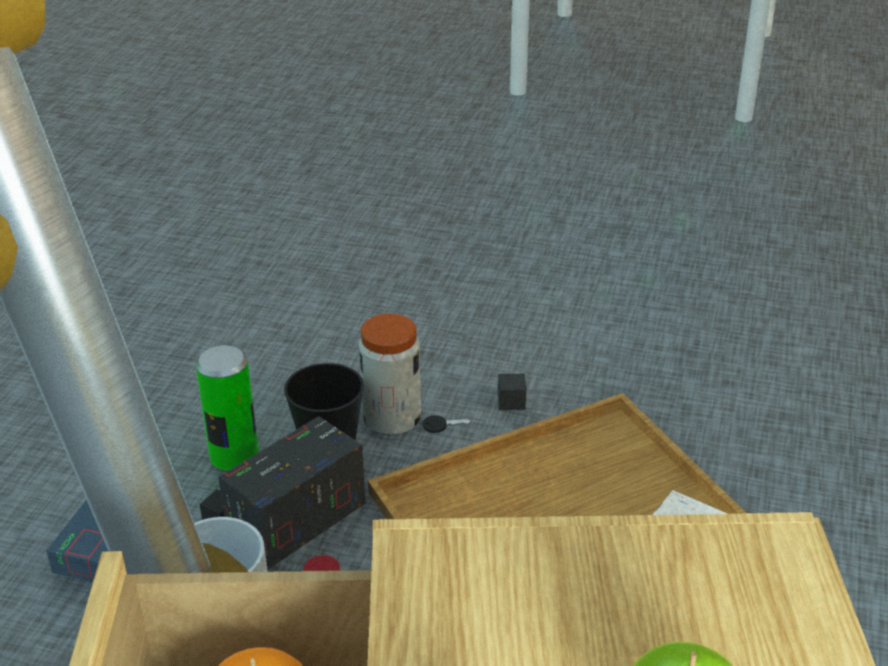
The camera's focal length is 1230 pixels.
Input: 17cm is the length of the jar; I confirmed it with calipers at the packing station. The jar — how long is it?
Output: 17cm.
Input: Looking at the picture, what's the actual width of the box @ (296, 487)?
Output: ~17cm.
